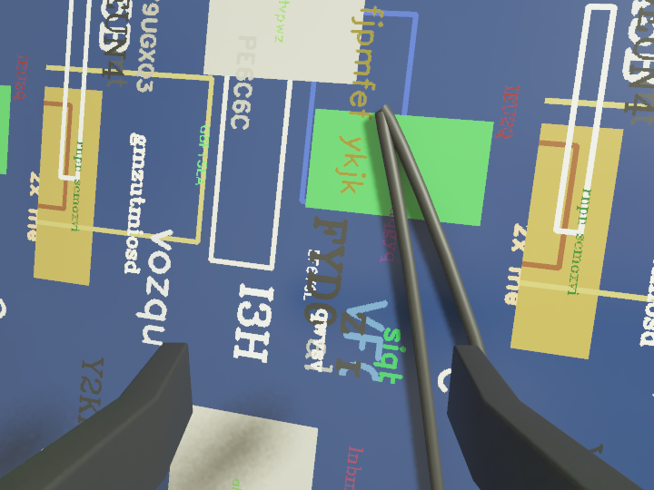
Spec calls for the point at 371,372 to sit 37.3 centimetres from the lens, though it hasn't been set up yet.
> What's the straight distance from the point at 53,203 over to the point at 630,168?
Measured point to point, the point at 53,203 and the point at 630,168 are 23.9 centimetres apart.
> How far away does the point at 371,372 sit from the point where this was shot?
The distance from the camera to the point at 371,372 is 20.3 centimetres.
